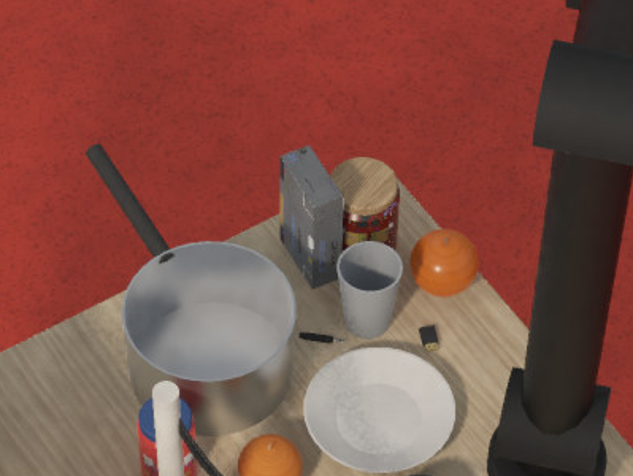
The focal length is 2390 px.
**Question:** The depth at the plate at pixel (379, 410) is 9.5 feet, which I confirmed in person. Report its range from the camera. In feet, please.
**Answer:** 9.5

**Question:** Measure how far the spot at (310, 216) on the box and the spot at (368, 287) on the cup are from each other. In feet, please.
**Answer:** 0.4

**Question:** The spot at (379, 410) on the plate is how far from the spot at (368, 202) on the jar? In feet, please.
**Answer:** 0.8

